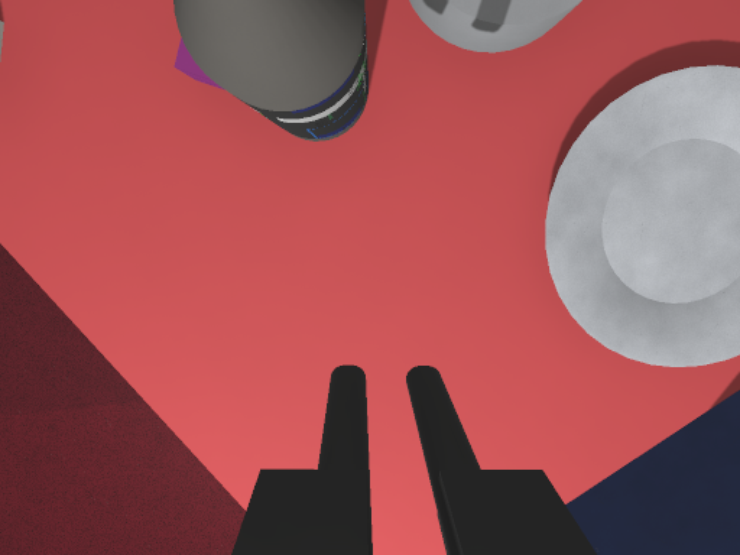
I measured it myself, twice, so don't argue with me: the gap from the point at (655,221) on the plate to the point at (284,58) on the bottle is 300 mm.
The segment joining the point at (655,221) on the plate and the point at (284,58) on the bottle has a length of 300 mm.
